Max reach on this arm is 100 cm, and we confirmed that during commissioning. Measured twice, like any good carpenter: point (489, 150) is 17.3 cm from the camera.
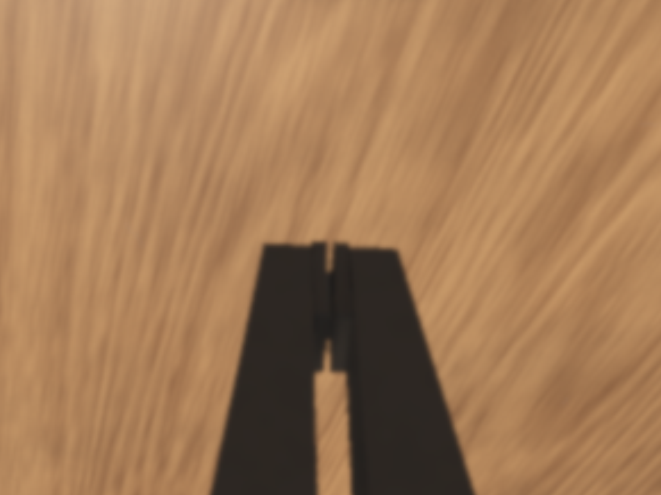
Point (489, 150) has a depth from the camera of 17.3 cm.
